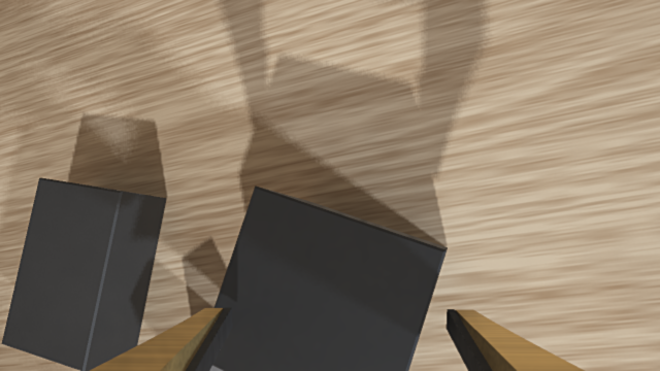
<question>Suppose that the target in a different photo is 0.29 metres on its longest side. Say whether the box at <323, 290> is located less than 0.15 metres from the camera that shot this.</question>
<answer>Yes.</answer>
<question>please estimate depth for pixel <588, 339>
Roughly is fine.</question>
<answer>Approximately 0.15 metres.</answer>
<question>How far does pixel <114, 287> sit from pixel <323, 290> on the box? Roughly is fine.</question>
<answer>Approximately 0.11 metres.</answer>
